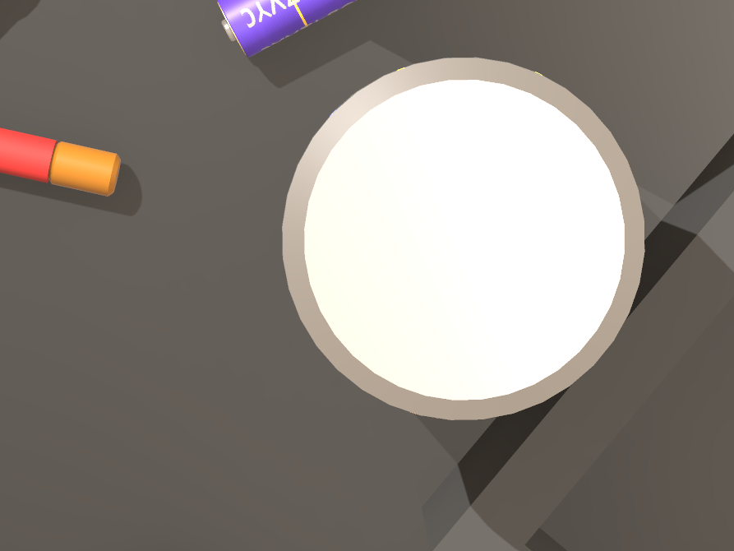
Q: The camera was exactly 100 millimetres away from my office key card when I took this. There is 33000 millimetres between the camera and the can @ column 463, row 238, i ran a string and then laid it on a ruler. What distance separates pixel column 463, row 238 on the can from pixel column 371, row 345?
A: 25 millimetres
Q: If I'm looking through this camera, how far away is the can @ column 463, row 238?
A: Roughly 606 millimetres. The 33000 millimetres figure must have the wrong number or unit.
